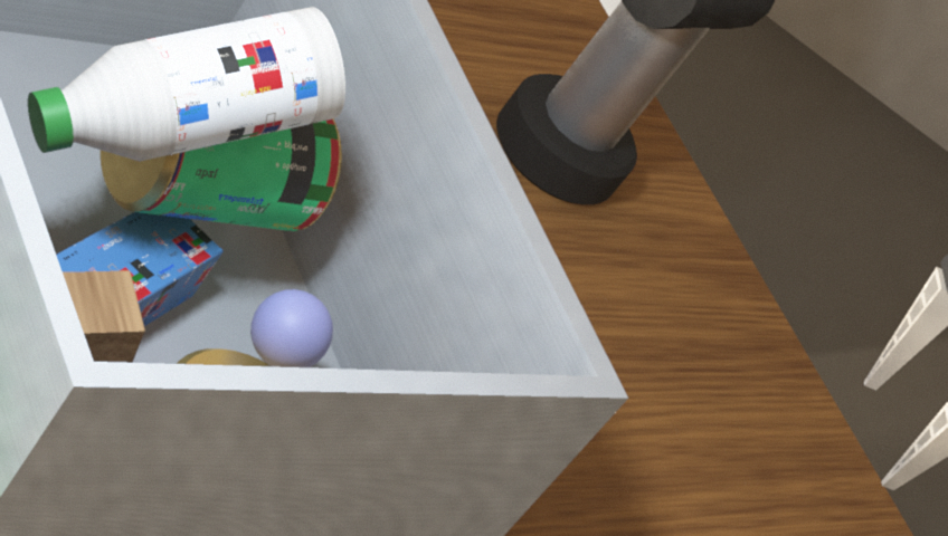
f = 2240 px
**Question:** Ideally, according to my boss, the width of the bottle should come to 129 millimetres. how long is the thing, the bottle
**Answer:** 155 millimetres

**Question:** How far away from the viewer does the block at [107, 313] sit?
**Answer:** 1070 millimetres

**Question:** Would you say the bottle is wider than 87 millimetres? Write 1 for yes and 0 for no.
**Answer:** 0

